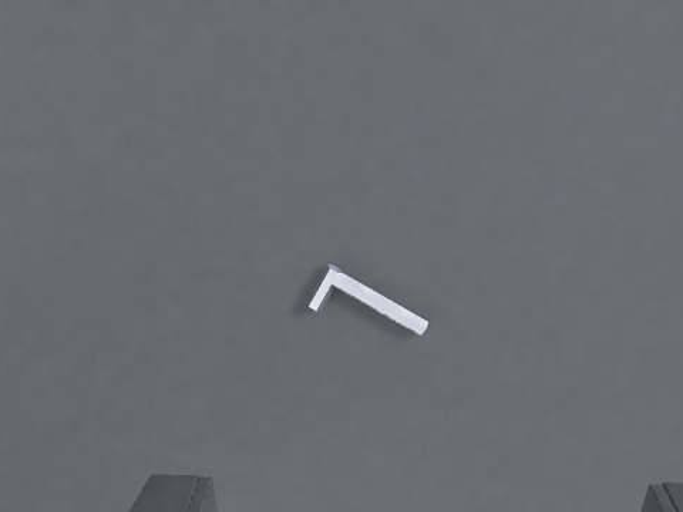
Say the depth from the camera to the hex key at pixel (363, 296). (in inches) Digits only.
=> 8.3
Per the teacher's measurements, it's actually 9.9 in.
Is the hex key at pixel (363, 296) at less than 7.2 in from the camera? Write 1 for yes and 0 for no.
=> 0
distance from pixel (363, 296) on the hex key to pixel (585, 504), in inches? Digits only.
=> 5.5
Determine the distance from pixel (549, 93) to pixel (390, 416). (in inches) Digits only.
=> 6.1
